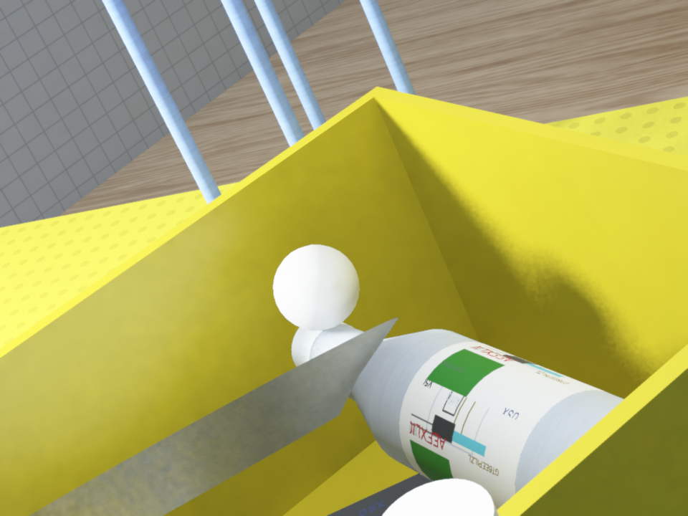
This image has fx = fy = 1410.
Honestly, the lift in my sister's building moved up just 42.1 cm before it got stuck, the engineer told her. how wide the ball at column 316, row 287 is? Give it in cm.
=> ~3.9 cm
